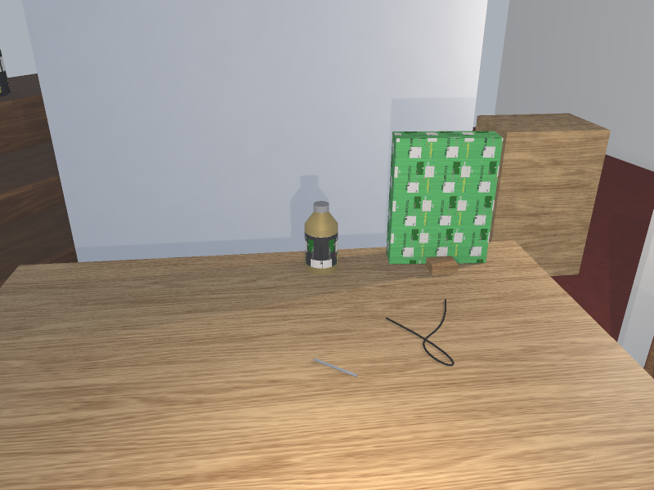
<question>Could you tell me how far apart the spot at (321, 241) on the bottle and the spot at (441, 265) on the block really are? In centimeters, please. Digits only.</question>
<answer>23.9</answer>
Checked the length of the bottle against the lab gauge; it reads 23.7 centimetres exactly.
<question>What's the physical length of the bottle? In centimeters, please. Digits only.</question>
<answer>23.7</answer>
